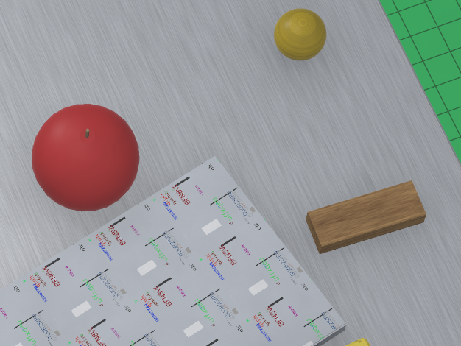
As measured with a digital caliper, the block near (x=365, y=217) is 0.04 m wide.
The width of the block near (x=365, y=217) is 0.04 m.
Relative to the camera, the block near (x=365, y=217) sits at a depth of 2.64 m.
